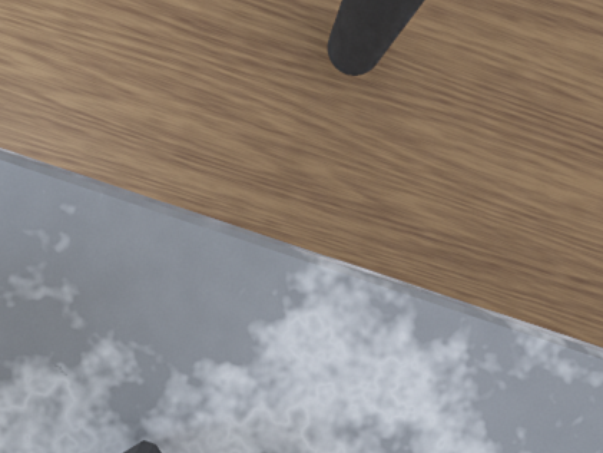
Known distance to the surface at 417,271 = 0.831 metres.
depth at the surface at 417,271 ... 0.831 metres
